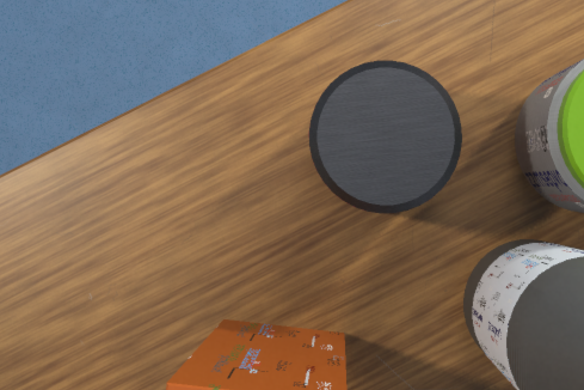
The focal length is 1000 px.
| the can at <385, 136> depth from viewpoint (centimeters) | 47.8 |
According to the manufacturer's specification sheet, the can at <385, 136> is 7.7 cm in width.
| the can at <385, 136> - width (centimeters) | 7.7 |
